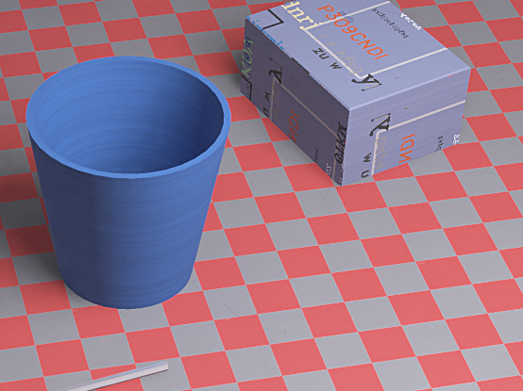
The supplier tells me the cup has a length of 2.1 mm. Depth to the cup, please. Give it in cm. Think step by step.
2.1 mm can't be right, so I'll go by the picture.
Real size ≈ 11.2 cm
Edge pixels: (81, 296), (144, 57)
Size in the image = √((144 − 81)² + (296 − 57)²) = 247 px
Focal length ≈ 1860 px
Depth = focal length × real size ÷ size in the image = 1860 × 11.2 ÷ 247 = 84.3 cm
